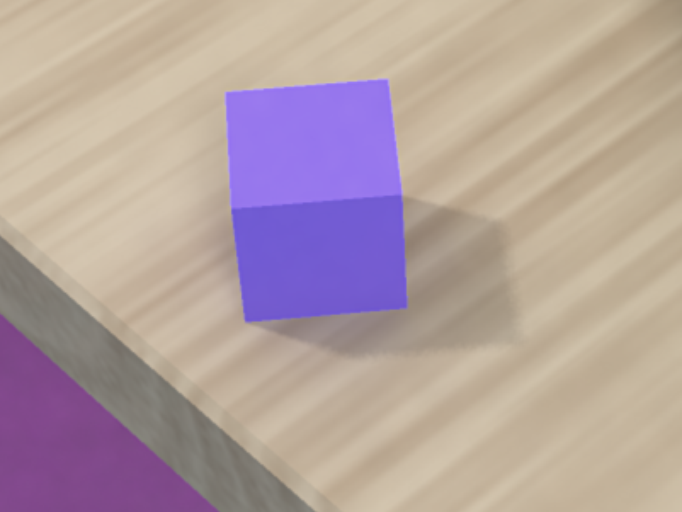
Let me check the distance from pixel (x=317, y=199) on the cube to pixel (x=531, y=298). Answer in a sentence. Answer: Measured point to point, pixel (x=317, y=199) on the cube and pixel (x=531, y=298) are 0.043 m apart.
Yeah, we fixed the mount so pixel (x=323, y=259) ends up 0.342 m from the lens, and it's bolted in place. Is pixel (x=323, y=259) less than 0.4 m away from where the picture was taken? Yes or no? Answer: yes
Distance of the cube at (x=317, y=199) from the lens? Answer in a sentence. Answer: The camera sees the cube at (x=317, y=199) at a depth of 0.333 m.
